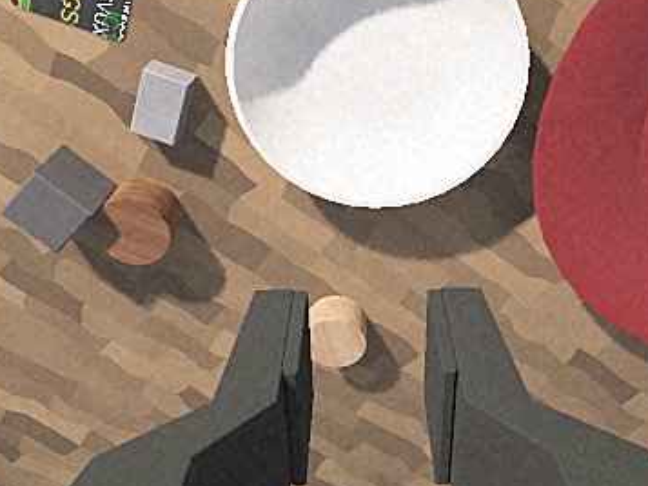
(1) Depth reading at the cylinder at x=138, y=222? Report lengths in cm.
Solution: 32.8
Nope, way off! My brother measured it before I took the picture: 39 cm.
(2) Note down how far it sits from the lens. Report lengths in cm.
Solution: 39
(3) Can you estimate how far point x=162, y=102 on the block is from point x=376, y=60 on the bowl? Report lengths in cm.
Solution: 12.5
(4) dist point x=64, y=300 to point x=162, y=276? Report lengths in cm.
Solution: 7.8
